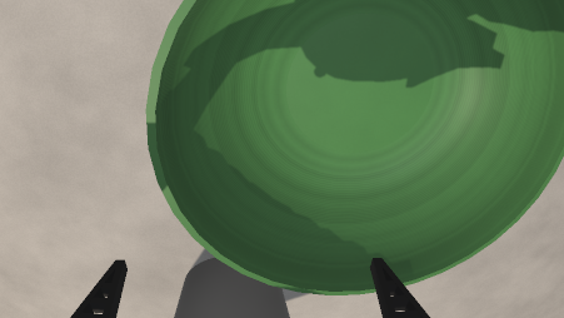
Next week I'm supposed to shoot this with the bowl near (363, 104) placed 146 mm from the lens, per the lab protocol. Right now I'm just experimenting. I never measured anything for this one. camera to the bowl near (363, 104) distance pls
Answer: Around 178 mm.
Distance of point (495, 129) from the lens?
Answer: Around 173 mm.
